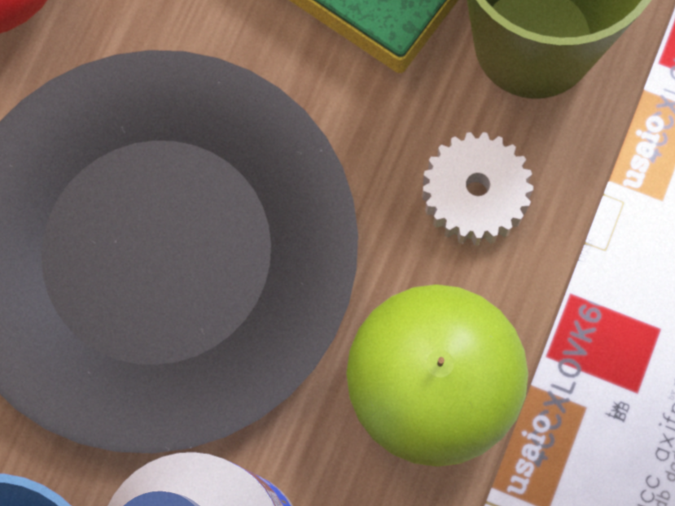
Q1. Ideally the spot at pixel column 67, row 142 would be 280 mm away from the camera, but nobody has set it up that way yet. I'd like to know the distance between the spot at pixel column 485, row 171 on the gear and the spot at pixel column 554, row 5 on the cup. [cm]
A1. 9.2 cm

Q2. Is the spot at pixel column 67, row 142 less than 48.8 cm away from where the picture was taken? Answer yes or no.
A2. No

